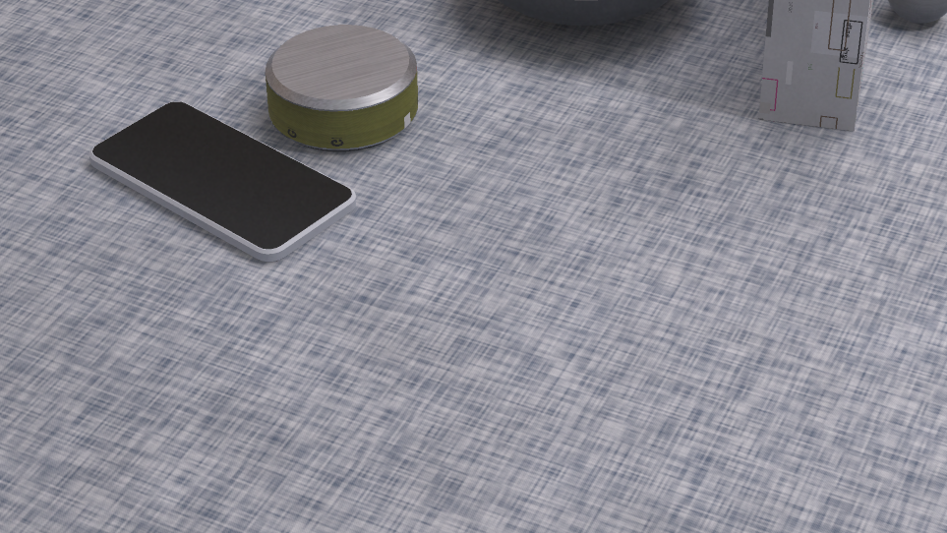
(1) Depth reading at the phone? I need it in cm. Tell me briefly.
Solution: About 107.3 centimetres from the camera.
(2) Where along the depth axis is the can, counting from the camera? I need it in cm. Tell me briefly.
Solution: Depth: 109.8 centimetres.
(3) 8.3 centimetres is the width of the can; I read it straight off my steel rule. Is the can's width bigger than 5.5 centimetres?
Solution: Yes.
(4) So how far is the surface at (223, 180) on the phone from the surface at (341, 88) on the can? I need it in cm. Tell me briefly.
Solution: It comes to 8.3 centimetres.
